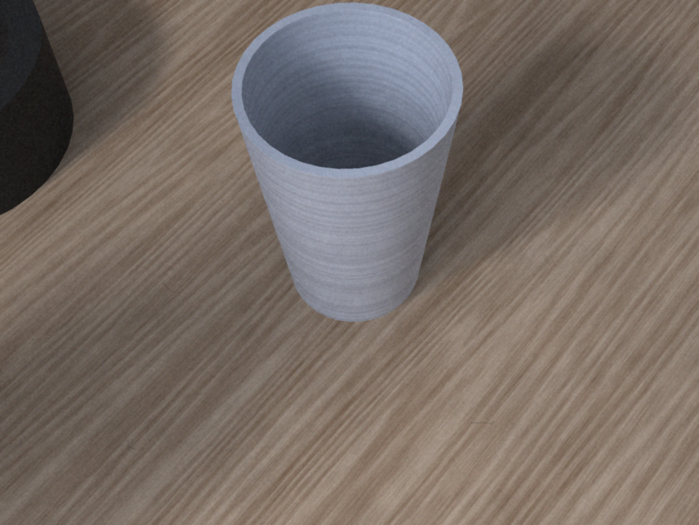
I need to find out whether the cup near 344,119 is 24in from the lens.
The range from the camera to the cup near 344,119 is 14.2in.
